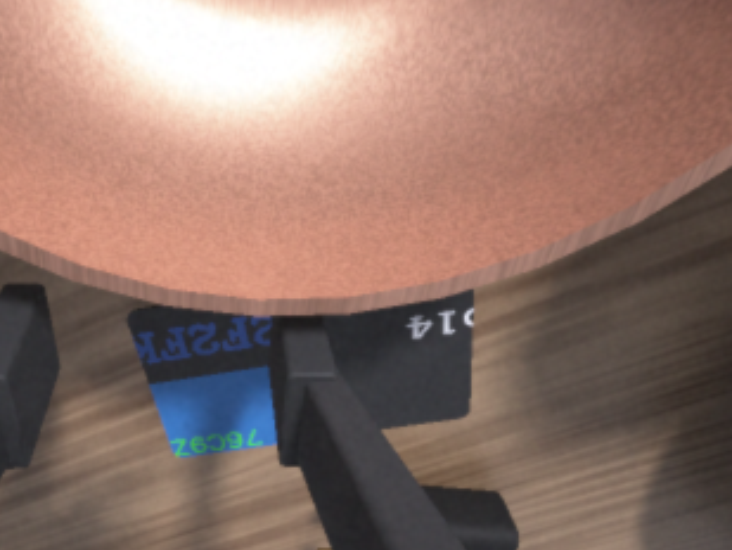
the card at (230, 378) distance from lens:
0.155 m.
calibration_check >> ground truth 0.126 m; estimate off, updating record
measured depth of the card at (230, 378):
0.126 m.
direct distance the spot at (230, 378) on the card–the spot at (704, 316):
0.099 m.
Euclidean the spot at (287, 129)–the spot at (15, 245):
0.042 m.
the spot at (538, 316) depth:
0.134 m.
